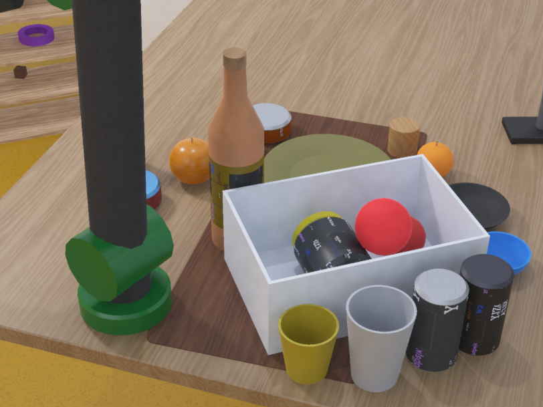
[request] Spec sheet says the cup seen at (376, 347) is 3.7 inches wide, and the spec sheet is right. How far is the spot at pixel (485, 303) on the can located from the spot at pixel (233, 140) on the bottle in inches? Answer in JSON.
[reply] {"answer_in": 19.5}
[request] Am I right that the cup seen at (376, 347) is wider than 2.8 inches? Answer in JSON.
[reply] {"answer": true}
